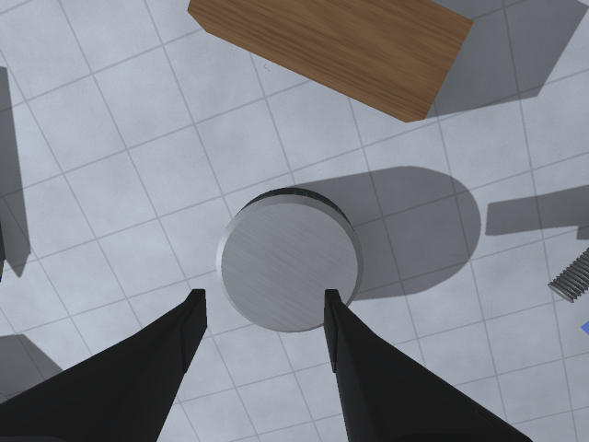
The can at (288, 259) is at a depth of 18 cm.
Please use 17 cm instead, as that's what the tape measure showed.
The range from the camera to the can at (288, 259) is 17 cm.
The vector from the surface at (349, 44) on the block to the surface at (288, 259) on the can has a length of 11 cm.
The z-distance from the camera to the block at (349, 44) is 15 cm.
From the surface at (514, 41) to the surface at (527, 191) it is 8 cm.
